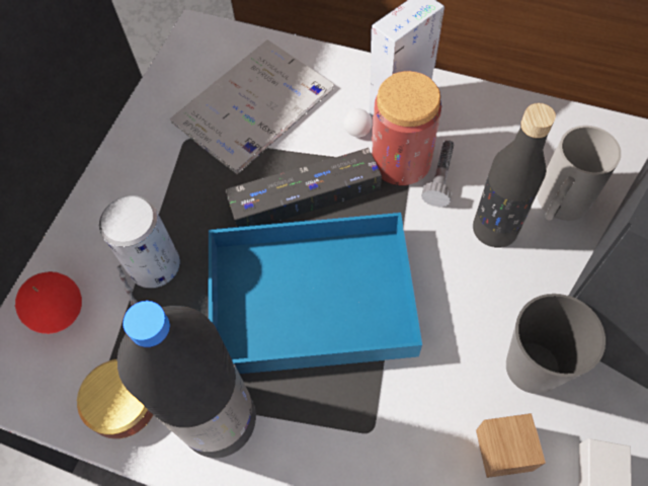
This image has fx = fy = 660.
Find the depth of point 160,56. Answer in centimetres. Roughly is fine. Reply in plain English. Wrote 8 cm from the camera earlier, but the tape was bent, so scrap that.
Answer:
Point 160,56 sits about 103 cm away.
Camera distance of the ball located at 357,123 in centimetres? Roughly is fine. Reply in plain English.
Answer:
Somewhere near 91 cm.
